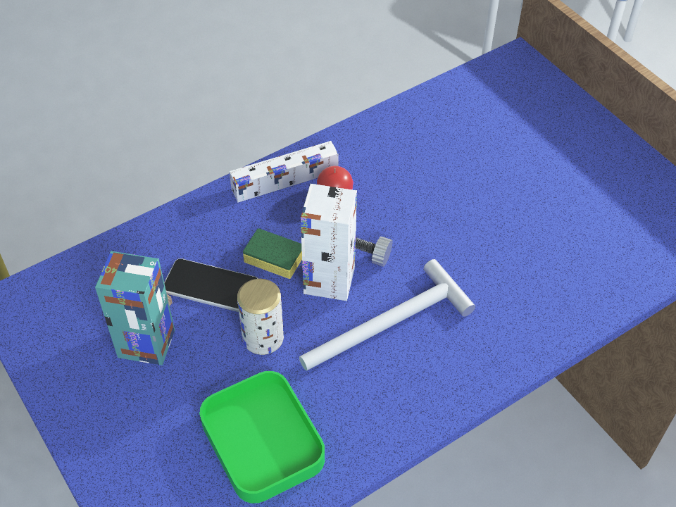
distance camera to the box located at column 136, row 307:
1.4 meters
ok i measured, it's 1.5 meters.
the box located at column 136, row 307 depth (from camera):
1.5 meters
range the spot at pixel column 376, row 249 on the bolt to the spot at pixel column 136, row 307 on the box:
0.4 meters
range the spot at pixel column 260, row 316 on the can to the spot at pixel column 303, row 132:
1.8 meters
